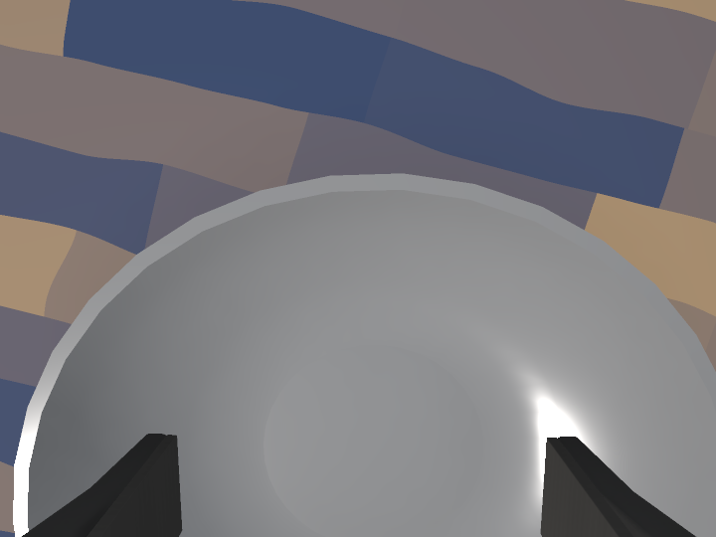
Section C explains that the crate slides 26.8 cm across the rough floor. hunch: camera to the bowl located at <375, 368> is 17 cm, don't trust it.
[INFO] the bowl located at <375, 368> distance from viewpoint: 14.3 cm.
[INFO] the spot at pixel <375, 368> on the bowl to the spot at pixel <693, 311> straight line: 8.9 cm.
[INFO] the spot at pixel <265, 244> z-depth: 11.5 cm.
